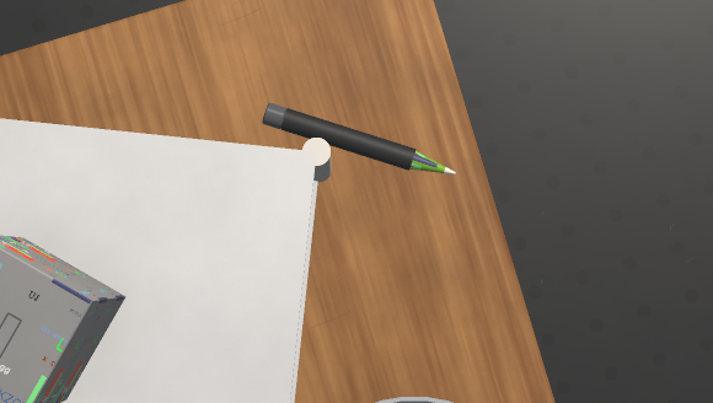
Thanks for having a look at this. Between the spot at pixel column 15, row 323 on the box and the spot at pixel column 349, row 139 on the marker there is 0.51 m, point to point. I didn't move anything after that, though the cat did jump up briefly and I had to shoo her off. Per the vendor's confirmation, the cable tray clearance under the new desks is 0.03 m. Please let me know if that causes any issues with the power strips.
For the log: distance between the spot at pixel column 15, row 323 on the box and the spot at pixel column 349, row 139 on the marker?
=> 0.51 m.
